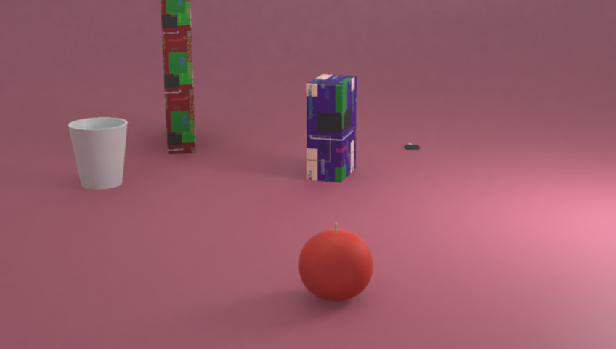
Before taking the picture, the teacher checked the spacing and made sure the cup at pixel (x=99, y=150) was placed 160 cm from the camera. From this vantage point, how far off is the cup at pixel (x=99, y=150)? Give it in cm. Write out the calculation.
Distance ~ 160.0 cm, as given
No estimate is needed, so the answer is 160.0 cm.
